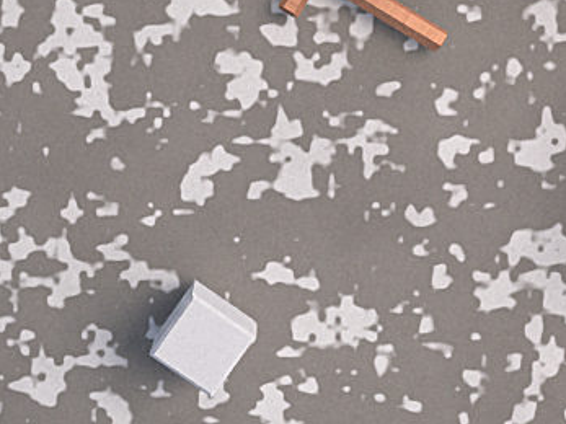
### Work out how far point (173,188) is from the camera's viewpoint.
24.6 cm.

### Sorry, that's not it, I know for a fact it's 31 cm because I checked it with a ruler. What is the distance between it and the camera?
31 cm.

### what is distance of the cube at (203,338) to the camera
28.7 cm.

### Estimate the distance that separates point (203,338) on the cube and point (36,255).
8.2 cm.

